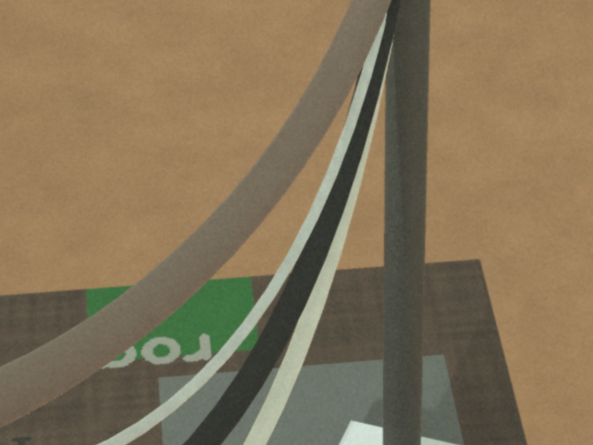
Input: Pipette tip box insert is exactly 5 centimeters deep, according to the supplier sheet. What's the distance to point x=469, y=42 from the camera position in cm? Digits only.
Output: 216.7
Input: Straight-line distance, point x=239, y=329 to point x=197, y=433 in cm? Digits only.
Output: 3
